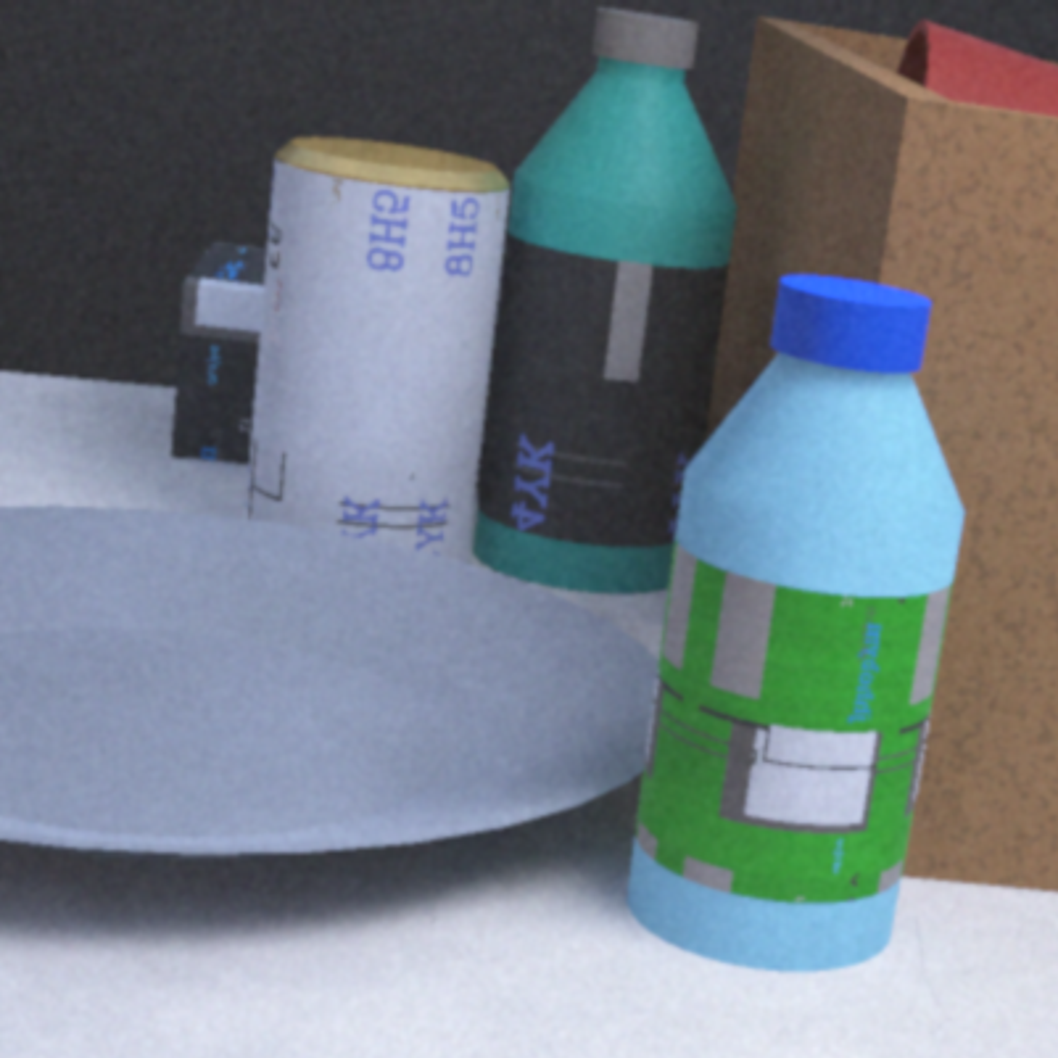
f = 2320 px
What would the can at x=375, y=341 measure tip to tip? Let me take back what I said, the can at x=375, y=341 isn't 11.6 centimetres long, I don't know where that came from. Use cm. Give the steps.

Distance from the camera ≈ 66.1 cm
Edges: (352, 534), (395, 146)
Span in pixels = √((395 − 352)² + (534 − 146)²) = 390 px
Real span = distance from the camera × span in pixels / focal length = 66.1 × 390 / 2320 = 11.1 cm
